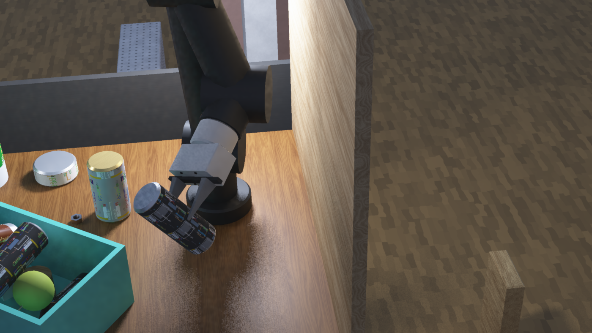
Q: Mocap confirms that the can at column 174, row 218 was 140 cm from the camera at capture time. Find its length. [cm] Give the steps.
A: Depth = 140.0 cm (your figure)
Endpoints: (138, 191), (211, 245)
Size in the image = sqrt((211 - 138)**2 + (245 - 191)**2) = 91 px
Focal length ~ 900 px
Actual size = depth * size in the image / focal length = 140.0 * 91 / 900 = 14.2 cm
